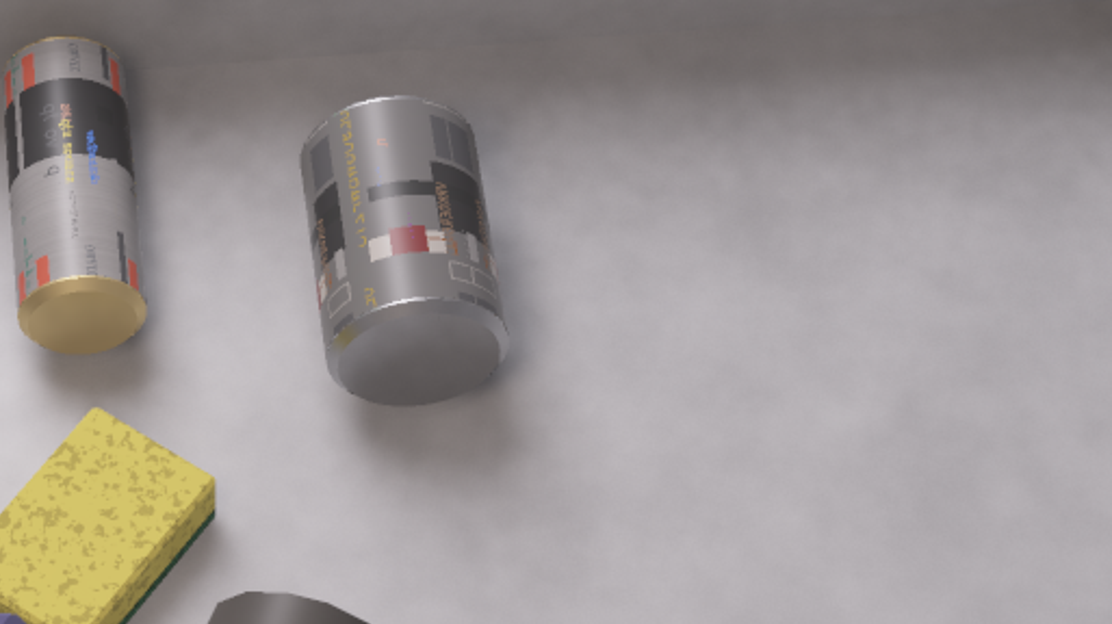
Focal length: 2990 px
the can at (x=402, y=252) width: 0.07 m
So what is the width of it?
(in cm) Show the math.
Physical span = 7.0 cm, as given
So the width is 7.0 cm.
